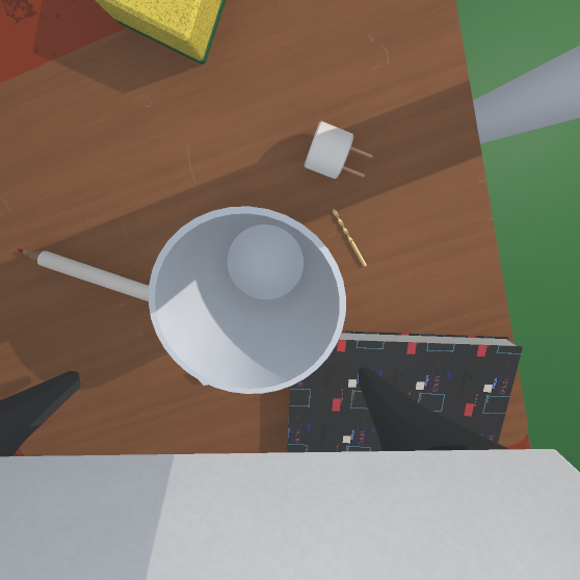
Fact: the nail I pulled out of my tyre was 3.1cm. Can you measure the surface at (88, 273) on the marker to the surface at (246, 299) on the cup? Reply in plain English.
About 11.9cm apart.
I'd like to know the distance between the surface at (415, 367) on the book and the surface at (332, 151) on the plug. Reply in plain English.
Around 17.2cm, point to point.
